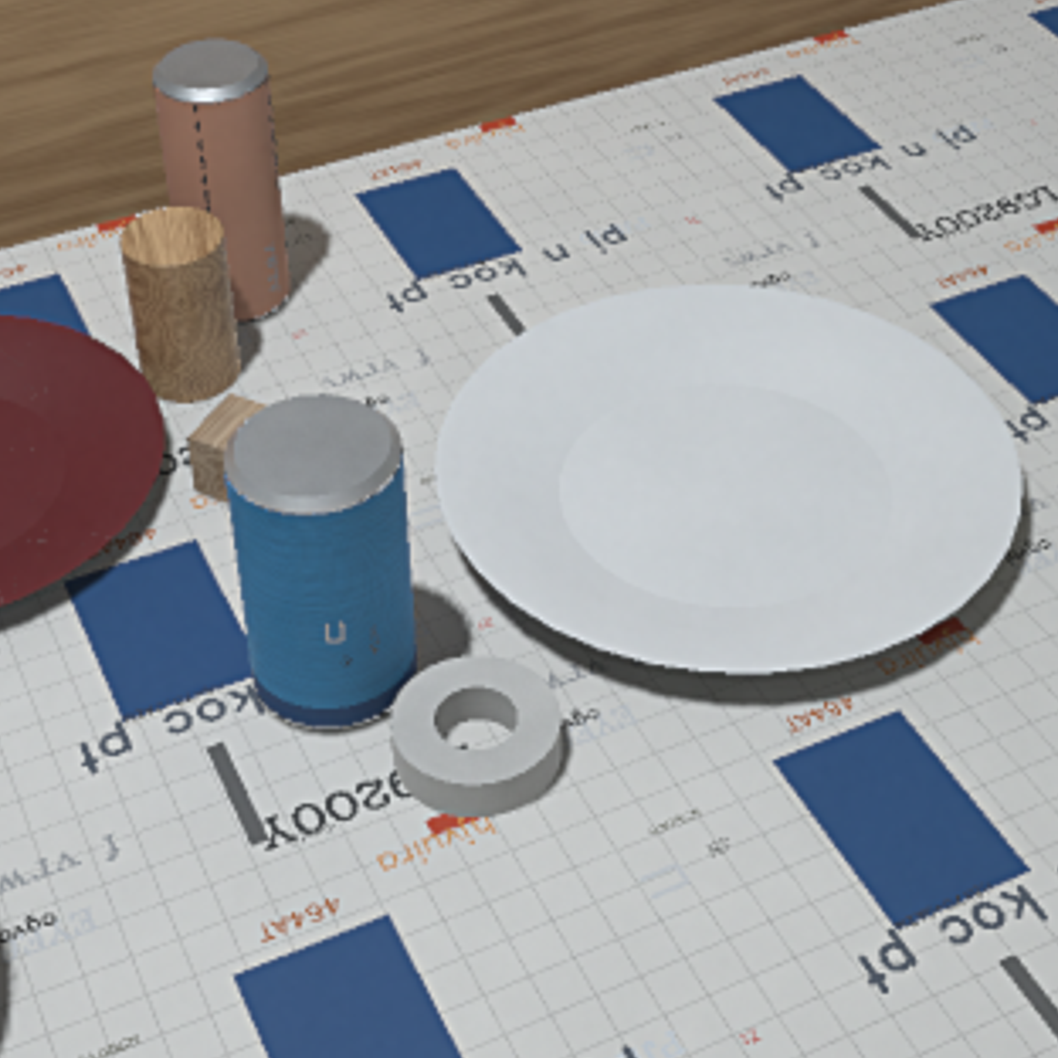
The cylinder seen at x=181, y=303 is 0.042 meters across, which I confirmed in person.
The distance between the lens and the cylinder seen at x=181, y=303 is 0.948 meters.
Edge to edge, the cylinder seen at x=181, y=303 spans 0.042 meters.
